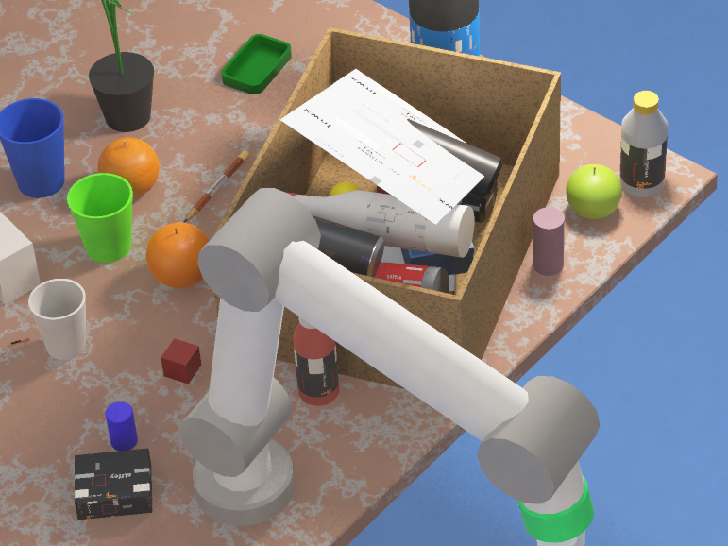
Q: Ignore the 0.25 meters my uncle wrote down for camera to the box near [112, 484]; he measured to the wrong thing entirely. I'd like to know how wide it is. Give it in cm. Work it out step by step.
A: Depth: about 266.0 cm
Edge pixels: (75, 487), (151, 480)
Span in the image = sqrt((151 - 75)^2 + (487 - 480)^2) = 76 px
Focal length: about 2410 px
Real span = depth * span in the image / focal length = 266.0 * 76 / 2410 = 8.4 cm
